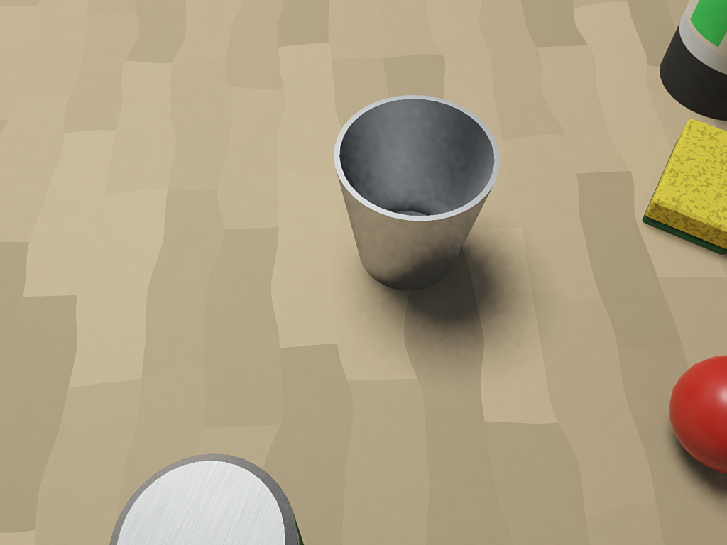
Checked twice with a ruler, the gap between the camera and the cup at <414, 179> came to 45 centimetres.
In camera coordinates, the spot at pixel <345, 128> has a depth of 39 centimetres.
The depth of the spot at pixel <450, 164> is 43 centimetres.
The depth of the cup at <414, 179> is 45 centimetres.
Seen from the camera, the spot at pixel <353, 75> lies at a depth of 55 centimetres.
